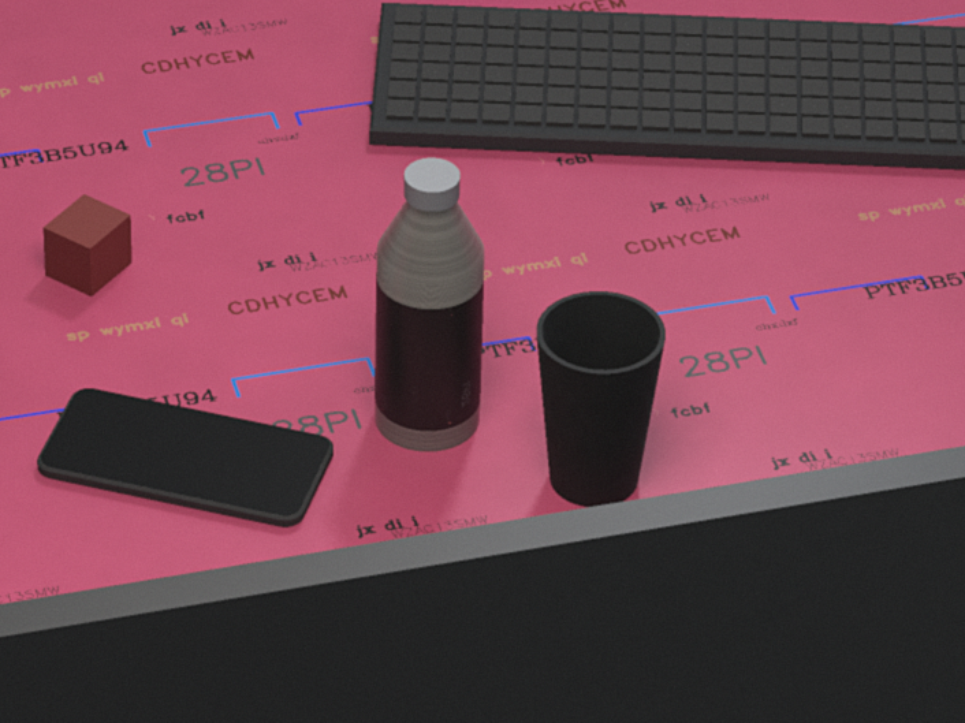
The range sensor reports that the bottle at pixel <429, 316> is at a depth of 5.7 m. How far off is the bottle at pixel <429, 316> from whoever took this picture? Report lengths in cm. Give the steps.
Depth = 570.0 cm, as given
There's nothing to calculate: the depth is 570.0 cm.
